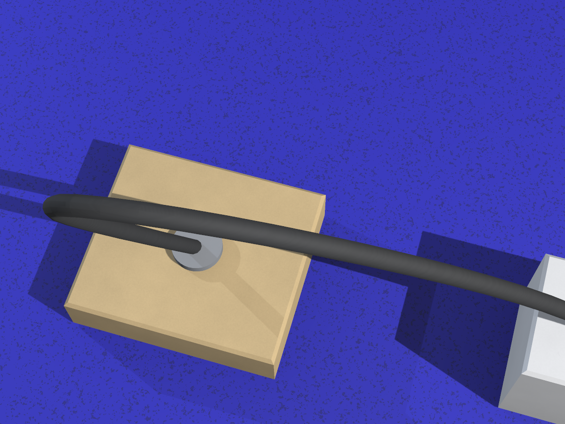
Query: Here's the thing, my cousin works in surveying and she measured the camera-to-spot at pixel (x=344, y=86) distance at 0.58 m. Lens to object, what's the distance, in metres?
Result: 0.58 m, as you mentioned.
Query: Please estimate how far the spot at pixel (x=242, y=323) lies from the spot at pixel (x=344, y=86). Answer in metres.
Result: 0.16 m
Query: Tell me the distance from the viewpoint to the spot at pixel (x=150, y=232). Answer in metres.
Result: It's 0.455 m away.
